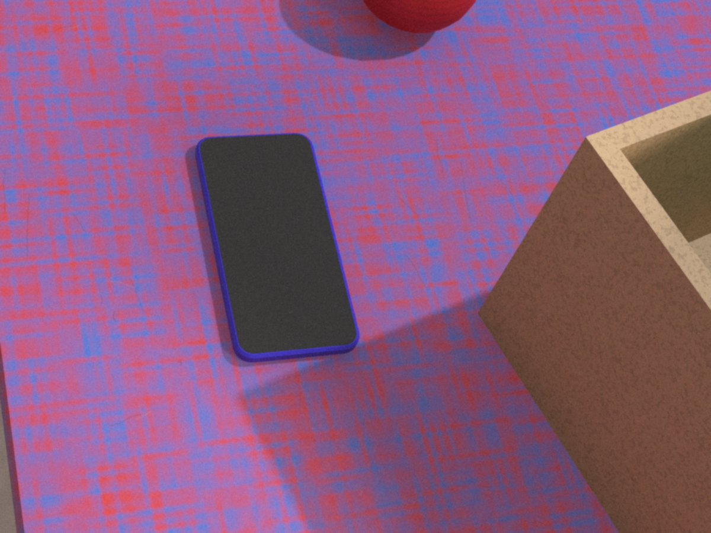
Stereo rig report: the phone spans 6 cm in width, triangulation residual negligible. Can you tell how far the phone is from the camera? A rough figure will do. 65 cm
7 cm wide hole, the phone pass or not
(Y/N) Y
